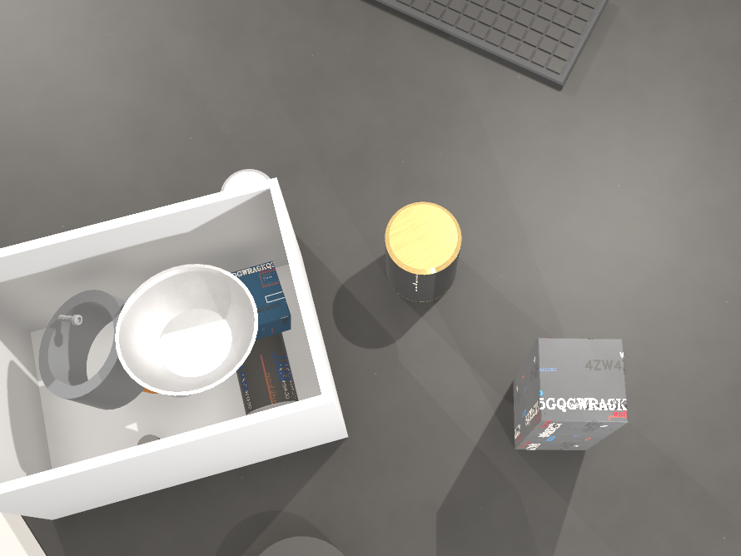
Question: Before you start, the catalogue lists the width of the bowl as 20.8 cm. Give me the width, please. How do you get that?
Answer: Actual size ≈ 20.8 cm (your figure)
There's nothing to calculate: the width is 20.8 cm.
